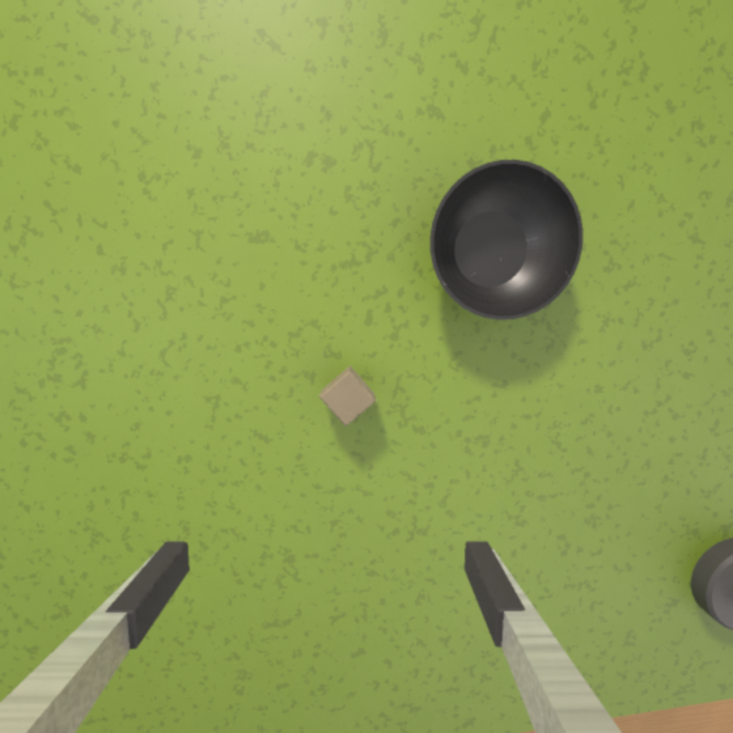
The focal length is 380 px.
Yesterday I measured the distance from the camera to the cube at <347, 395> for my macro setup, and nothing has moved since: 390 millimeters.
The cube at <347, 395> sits 390 millimeters from the camera.
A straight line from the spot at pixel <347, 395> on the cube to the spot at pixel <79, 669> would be 308 millimeters long.
